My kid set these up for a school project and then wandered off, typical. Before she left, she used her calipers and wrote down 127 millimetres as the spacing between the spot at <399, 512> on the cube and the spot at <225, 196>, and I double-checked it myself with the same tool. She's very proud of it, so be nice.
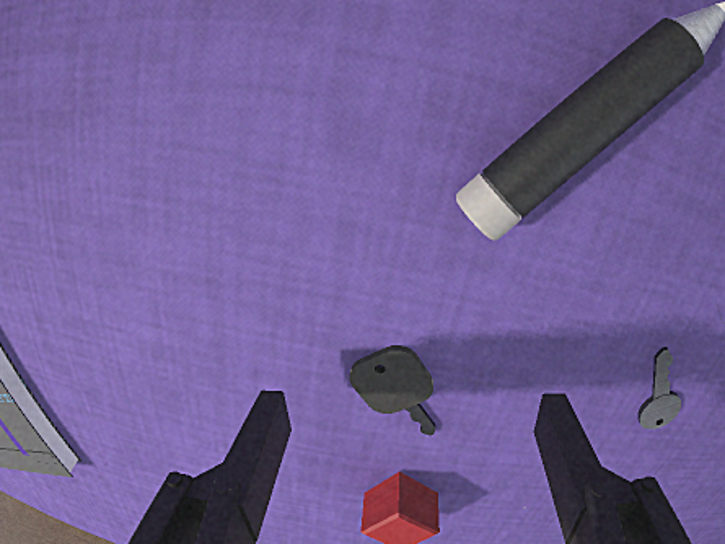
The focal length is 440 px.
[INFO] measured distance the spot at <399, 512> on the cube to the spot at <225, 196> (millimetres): 127
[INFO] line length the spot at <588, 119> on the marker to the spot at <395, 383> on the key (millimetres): 100
